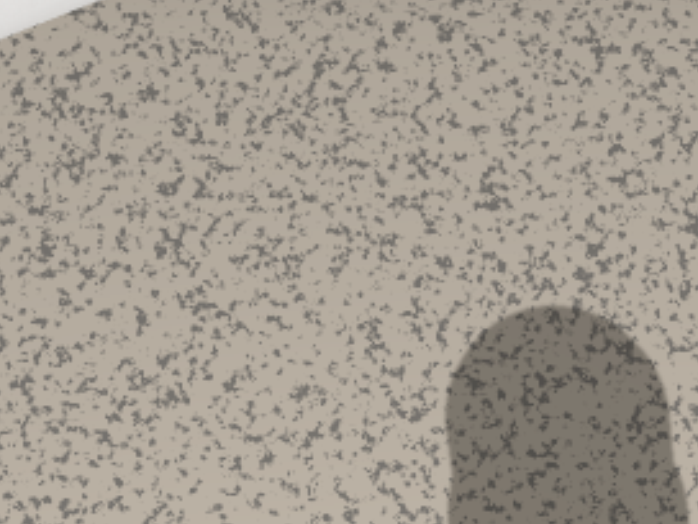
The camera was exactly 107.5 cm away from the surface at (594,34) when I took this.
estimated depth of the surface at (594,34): 107.5 cm
